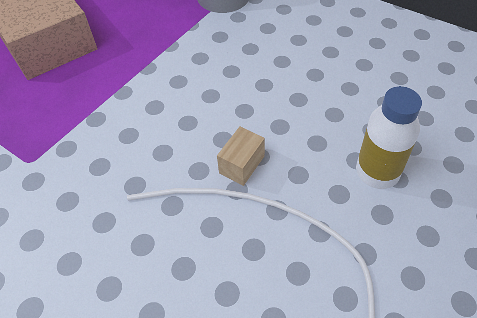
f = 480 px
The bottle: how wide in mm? 41 millimeters.
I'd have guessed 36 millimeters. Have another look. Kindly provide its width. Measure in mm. 41 millimeters.
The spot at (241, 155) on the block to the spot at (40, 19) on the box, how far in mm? 271 millimeters.
